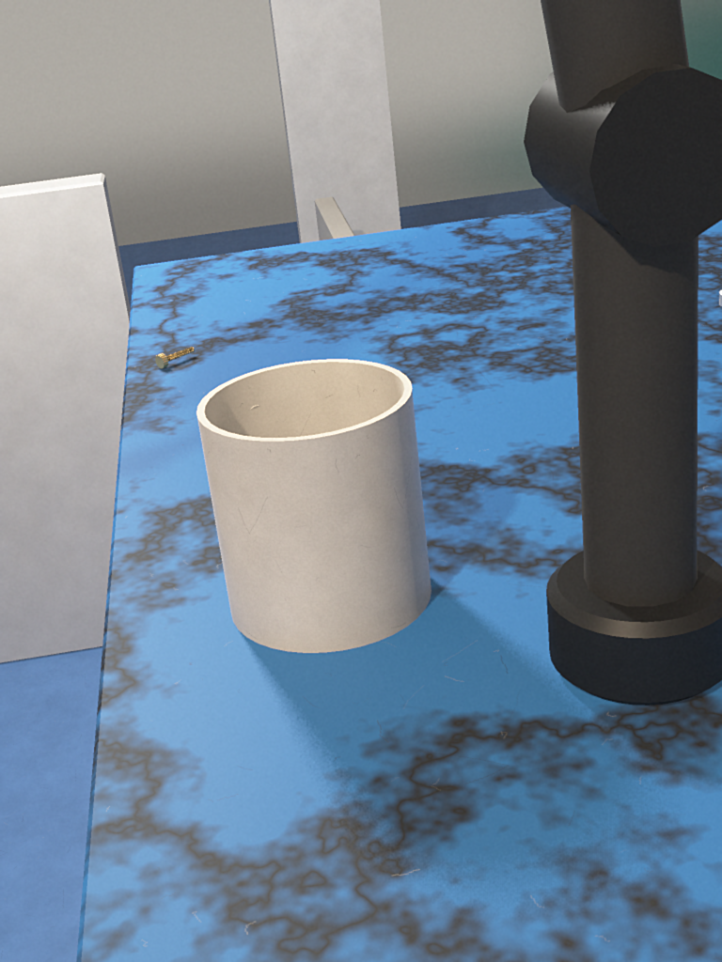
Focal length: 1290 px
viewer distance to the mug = 19 in
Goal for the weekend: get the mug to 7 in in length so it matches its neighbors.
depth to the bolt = 34 in
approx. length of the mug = 5 in
